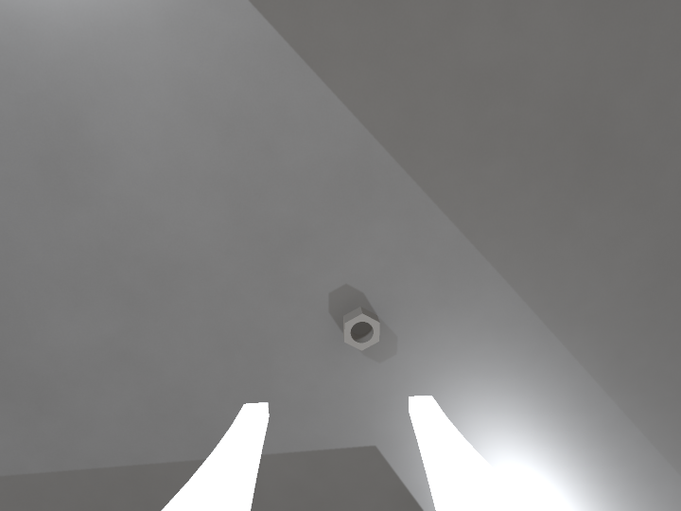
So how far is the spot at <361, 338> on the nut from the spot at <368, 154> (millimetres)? 100
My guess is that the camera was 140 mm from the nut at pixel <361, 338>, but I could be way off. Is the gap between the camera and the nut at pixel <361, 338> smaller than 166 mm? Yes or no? No.
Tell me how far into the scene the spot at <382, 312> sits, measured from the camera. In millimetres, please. 227
